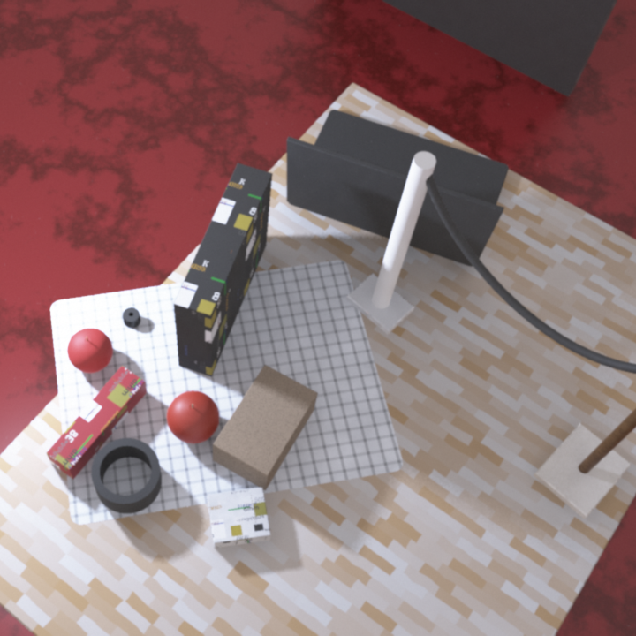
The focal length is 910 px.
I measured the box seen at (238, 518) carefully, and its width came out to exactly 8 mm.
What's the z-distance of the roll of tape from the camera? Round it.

137 cm

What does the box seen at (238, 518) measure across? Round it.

It looks closer to 8 cm, so I'd double-check that 8 mm.

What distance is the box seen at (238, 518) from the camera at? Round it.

132 cm

